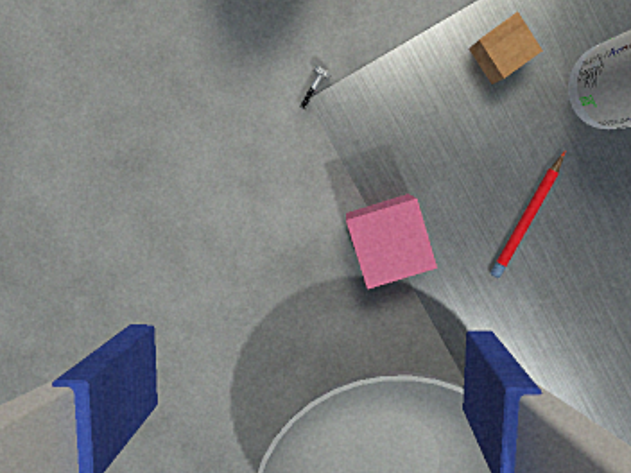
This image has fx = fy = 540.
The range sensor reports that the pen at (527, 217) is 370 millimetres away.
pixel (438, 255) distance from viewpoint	385 millimetres
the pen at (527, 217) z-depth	370 millimetres
